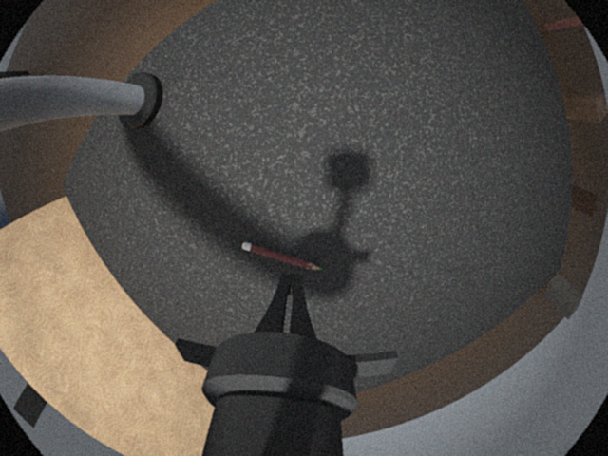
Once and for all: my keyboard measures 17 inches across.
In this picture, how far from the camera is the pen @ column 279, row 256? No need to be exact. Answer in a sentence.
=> The camera is separated from the pen @ column 279, row 256 by 12 inches.
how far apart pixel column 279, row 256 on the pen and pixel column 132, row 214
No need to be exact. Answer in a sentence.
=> Taking depth into account, pixel column 279, row 256 on the pen and pixel column 132, row 214 are 11 inches apart.
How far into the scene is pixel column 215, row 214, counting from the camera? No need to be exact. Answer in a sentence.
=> The camera sees pixel column 215, row 214 at a depth of 12 inches.
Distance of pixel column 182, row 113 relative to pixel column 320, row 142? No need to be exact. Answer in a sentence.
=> From pixel column 320, row 142 to pixel column 182, row 113 it is 8 inches.
